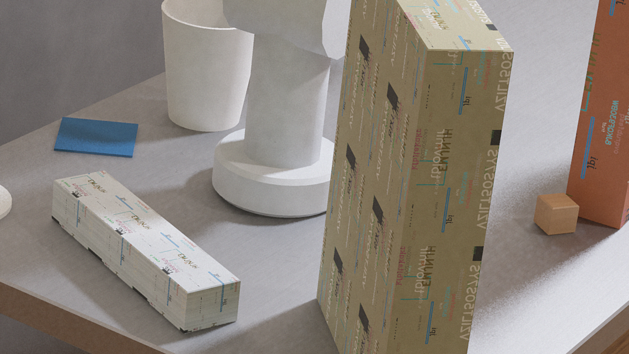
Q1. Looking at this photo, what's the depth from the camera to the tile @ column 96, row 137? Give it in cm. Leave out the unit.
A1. 178

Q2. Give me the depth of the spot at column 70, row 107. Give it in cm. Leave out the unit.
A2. 240

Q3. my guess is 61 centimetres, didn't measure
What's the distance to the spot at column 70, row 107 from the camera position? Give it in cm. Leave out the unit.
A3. 240

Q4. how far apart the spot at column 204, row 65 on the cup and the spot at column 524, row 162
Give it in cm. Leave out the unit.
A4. 30

